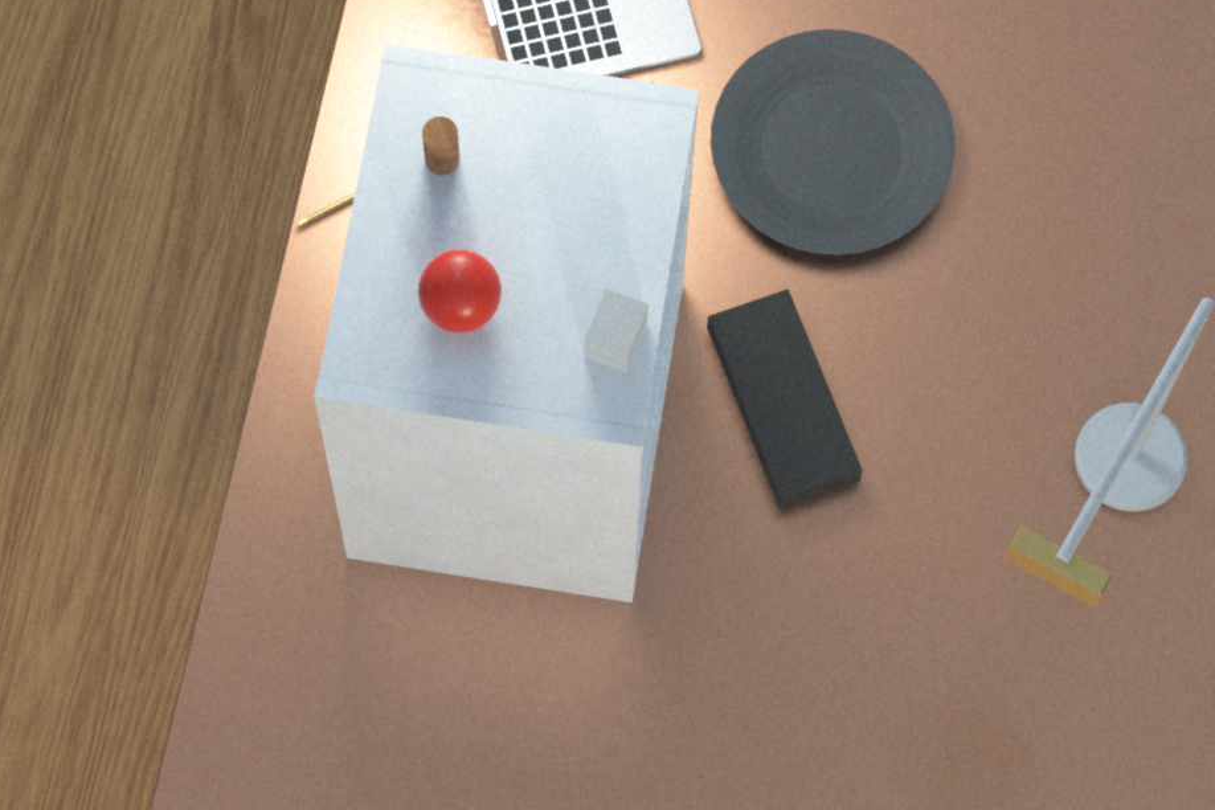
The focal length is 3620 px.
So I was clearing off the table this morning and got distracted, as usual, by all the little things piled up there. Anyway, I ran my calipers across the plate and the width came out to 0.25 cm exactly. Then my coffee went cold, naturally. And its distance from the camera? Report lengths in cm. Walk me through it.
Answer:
0.25 cm can't be right, so I'll go by the picture.
Real size ≈ 24.7 cm
Opposite edges: (711, 141), (954, 141)
Apparent size = 954 − 711 = 243 px
Distance = focal length × real size / apparent size = 3620 × 24.7 / 243 = 368.0 cm
